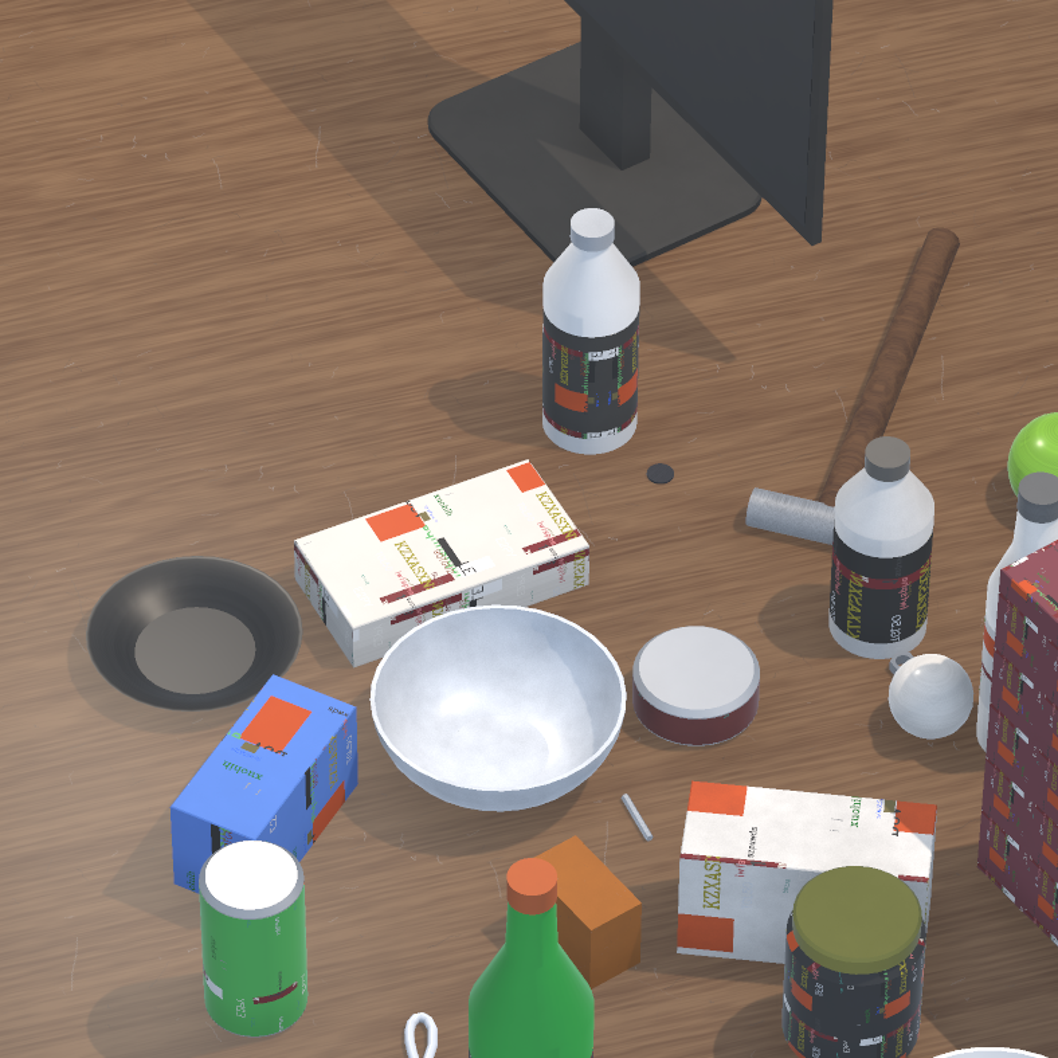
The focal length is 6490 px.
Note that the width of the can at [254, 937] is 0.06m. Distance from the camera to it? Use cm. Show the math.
True span = 6.0 cm (from the question)
Endpoints: (202, 940), (305, 937)
Span in pixels = √((305 − 202)² + (940 − 937)²) = 103 px
Distance from the camera = focal length × true span ÷ span in pixels = 6490 × 6.0 ÷ 103 = 378.1 cm
